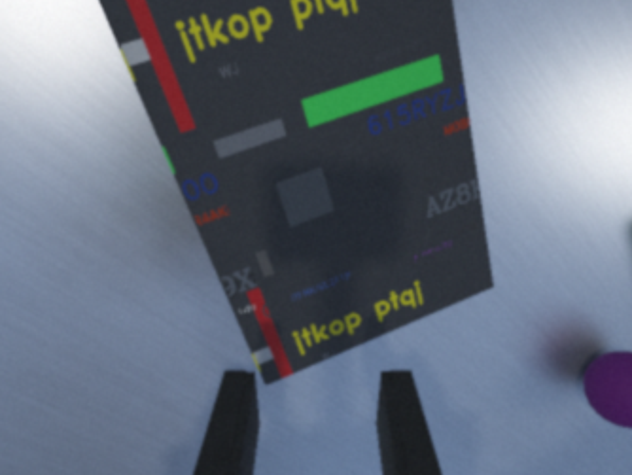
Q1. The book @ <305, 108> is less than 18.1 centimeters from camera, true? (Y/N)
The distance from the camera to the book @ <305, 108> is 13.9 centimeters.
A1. Y

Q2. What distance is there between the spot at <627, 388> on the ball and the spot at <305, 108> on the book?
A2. 18.1 centimeters

